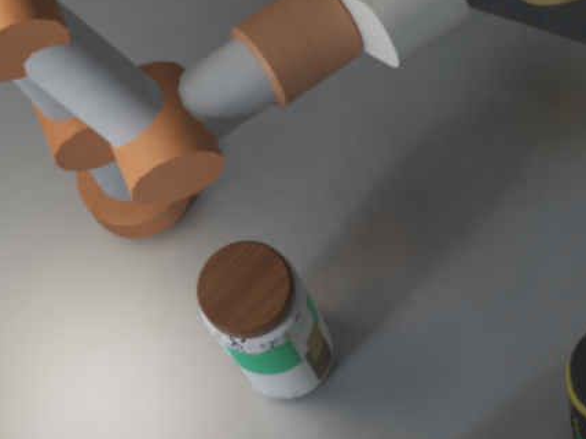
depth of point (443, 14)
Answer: 1061 mm
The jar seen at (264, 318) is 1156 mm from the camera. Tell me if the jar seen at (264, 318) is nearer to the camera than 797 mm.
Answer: No
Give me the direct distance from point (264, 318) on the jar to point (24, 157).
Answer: 335 mm
